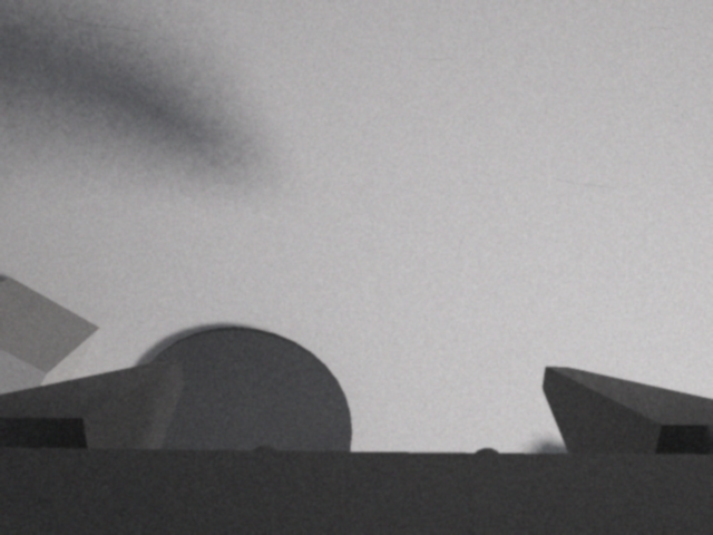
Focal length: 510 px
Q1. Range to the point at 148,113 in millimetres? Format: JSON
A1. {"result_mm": 189}

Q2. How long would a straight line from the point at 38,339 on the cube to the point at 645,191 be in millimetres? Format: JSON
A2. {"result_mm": 237}

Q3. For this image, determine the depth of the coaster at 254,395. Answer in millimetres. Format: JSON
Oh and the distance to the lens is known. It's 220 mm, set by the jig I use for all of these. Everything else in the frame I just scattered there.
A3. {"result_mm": 220}

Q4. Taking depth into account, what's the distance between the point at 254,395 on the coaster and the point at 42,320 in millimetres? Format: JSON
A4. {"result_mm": 88}

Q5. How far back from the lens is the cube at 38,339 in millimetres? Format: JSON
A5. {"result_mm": 187}

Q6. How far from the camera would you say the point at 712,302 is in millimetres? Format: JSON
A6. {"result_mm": 215}

